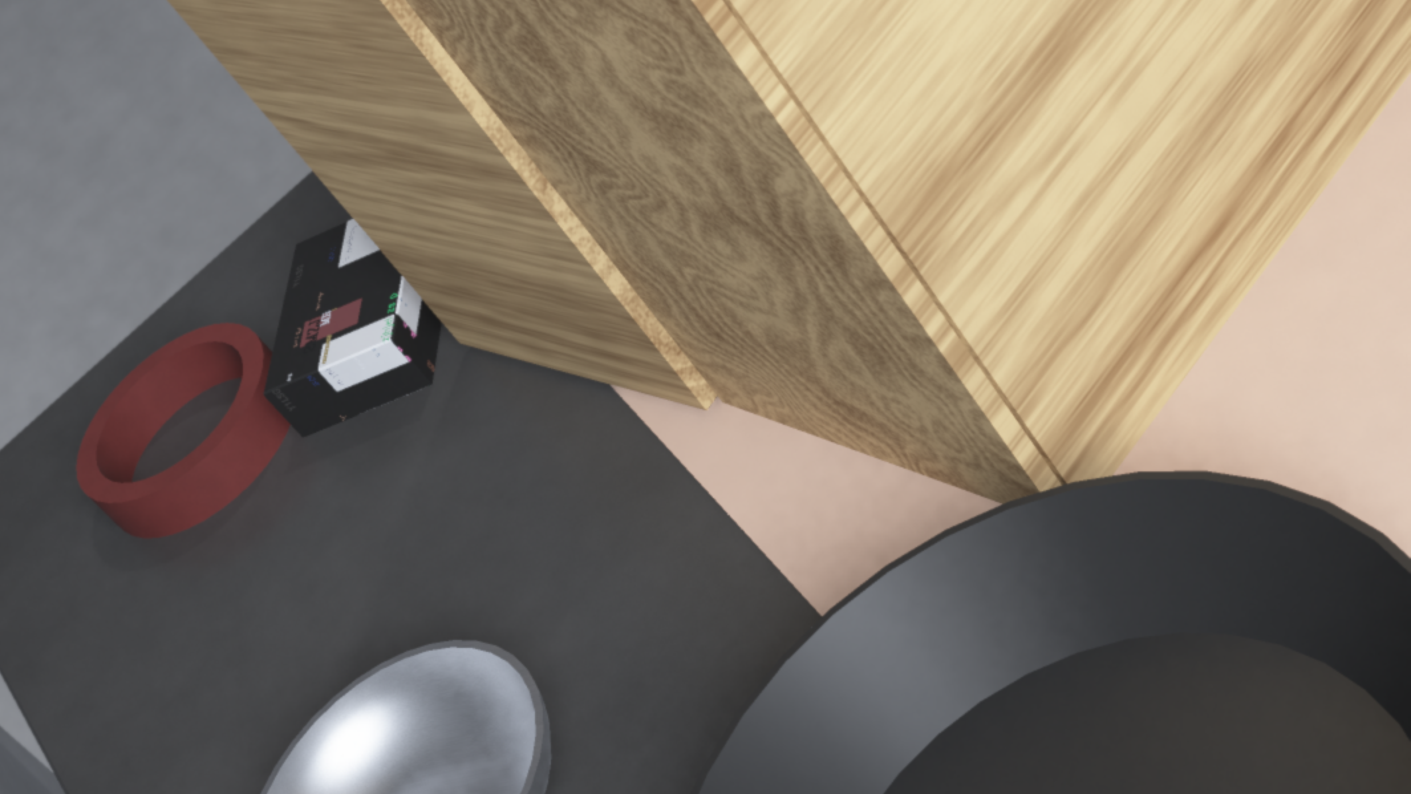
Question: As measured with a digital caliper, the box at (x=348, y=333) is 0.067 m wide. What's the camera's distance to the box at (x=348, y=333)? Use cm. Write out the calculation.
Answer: Physical span ≈ 6.7 cm, as given
Opposite edges: (272, 351), (416, 292)
Span in pixels = √((416 - 272)² + (351 - 292)²) = 156 px
Focal length ≈ 2690 px
Distance from the camera = focal length · physical span / span in pixels = 2690 · 6.7 / 156 = 115.5 cm
